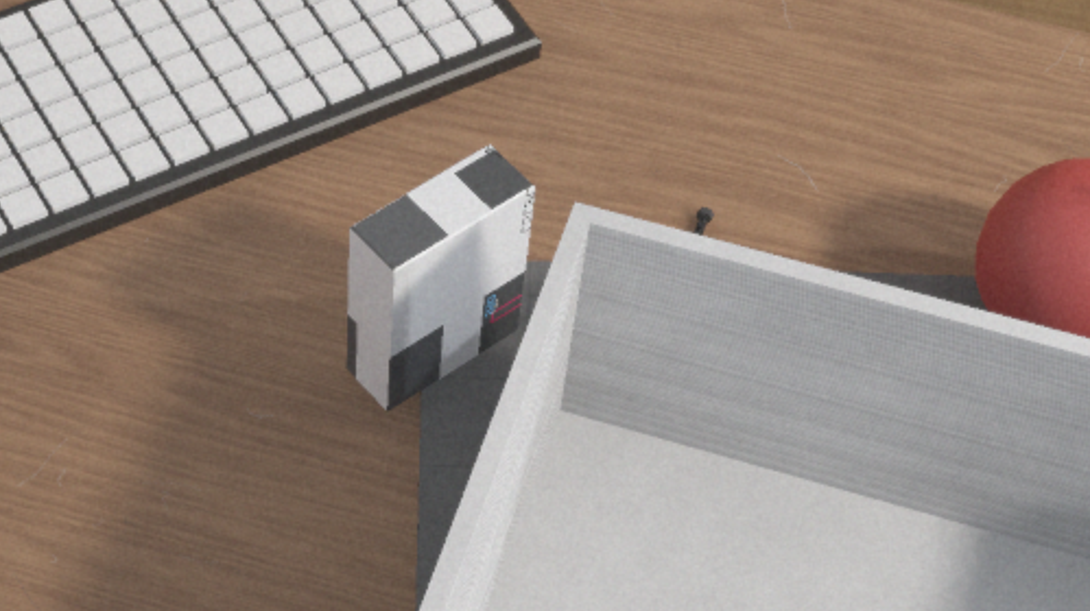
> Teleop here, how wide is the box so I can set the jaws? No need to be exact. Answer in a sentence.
The true width of the box is 8 cm.
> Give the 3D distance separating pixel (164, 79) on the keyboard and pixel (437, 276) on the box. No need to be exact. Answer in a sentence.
The 3D distance between pixel (164, 79) on the keyboard and pixel (437, 276) on the box comes to 20 cm.
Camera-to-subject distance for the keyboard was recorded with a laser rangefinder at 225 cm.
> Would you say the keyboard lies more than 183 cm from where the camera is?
yes
